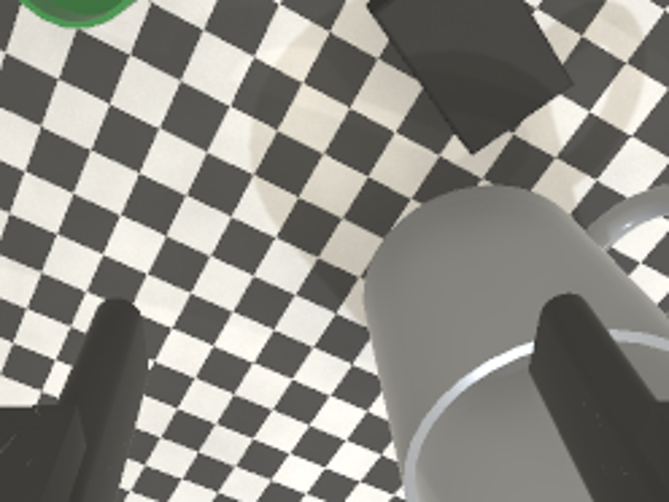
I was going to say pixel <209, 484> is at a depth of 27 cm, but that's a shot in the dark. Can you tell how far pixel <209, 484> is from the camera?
31.1 cm
